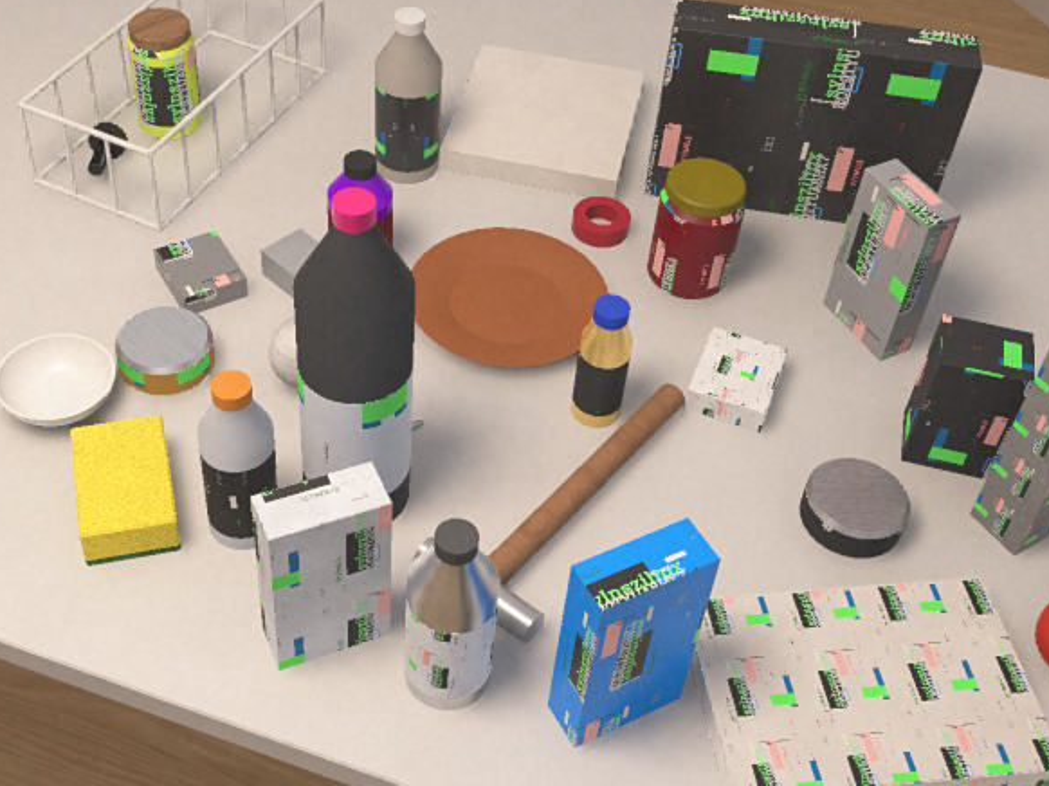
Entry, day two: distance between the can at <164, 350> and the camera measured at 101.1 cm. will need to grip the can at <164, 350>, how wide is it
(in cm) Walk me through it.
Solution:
Depth ≈ 101.1 cm (from the question)
Endpoints: (116, 350), (213, 350)
Apparent size = 213 - 116 = 97 px
Focal length ≈ 1430 px
True size = depth · apparent size / focal length = 101.1 · 97 / 1430 = 6.9 cm
